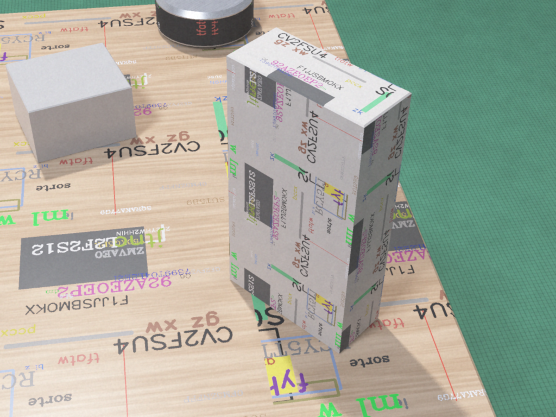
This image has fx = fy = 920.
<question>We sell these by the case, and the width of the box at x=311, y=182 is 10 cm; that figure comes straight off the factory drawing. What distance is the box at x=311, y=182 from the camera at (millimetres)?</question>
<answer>490 mm.</answer>
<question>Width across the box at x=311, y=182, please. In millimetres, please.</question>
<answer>100 mm.</answer>
